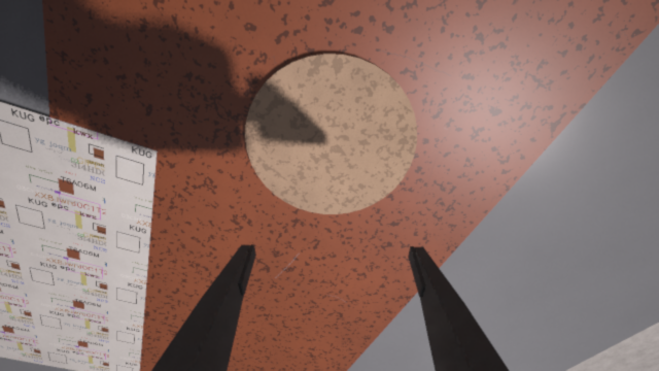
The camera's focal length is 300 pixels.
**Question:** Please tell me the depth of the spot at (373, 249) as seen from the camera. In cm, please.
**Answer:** 21.9 centimeters

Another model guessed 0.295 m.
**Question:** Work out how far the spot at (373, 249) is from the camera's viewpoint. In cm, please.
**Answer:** 21.9 centimeters

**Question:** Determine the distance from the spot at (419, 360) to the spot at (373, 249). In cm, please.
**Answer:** 16.5 centimeters

